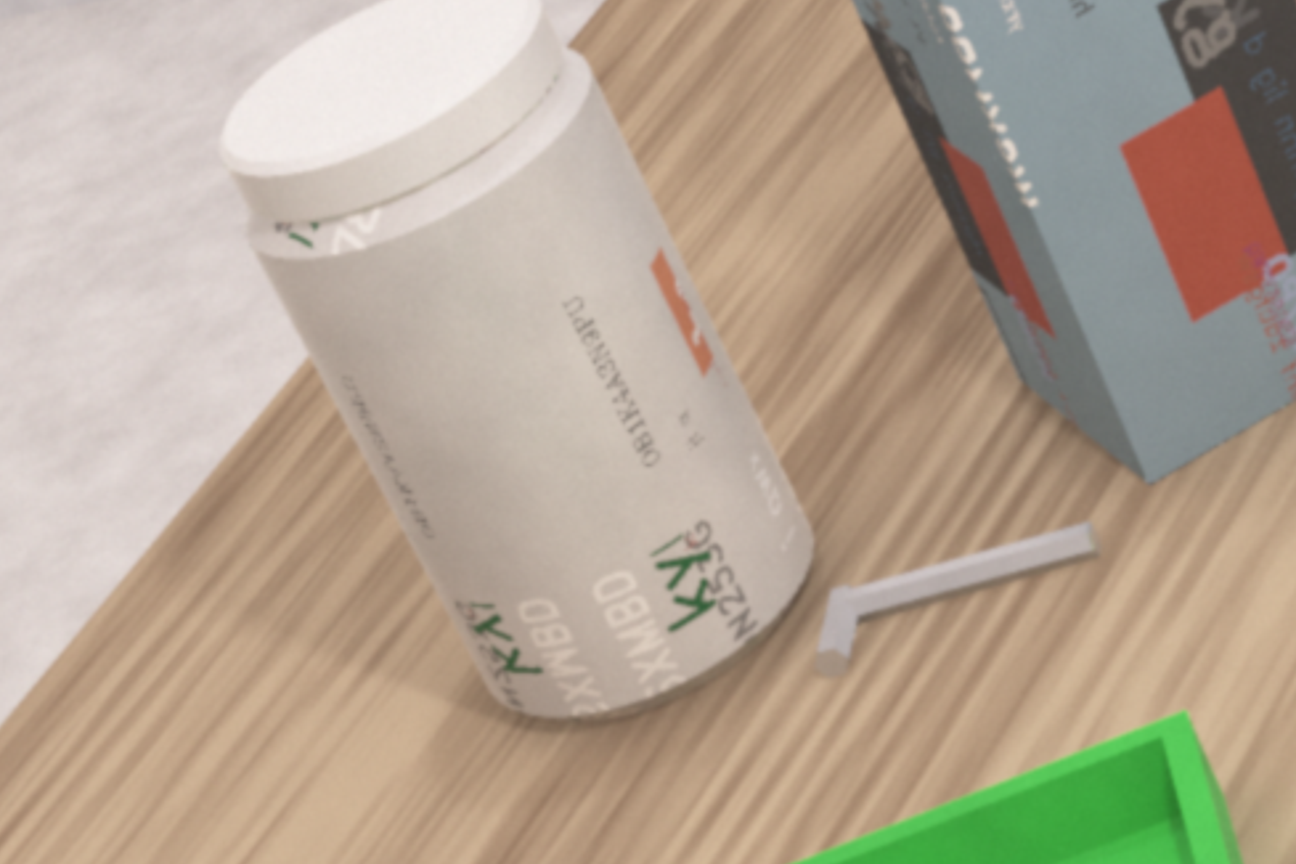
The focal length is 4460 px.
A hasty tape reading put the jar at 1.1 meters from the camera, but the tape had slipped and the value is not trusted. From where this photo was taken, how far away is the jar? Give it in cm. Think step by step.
Real size ≈ 7.8 cm
Edge pixels: (355, 436), (686, 270)
Size in pixels = √((686 - 355)² + (436 - 270)²) = 370 px
Depth = focal length · real size / size in pixels = 4460 · 7.8 / 370 = 94.0 cm
